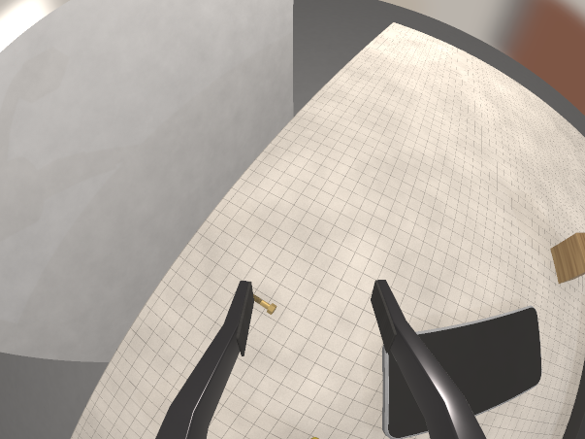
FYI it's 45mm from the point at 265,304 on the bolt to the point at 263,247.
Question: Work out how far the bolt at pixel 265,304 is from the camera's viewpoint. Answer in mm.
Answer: Around 166 millimeters

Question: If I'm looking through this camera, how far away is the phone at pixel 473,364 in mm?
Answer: Around 133 millimeters

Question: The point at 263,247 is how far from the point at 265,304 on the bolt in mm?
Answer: 45 millimeters

